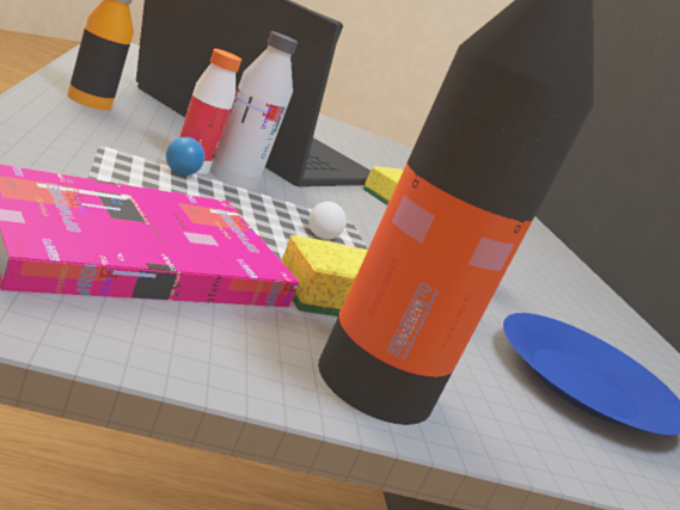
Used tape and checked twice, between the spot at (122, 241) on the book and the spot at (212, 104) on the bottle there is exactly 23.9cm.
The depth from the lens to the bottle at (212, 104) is 61.8cm.
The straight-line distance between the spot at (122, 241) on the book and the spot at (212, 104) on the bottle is 23.9cm.
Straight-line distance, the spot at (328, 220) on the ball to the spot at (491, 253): 25.6cm.
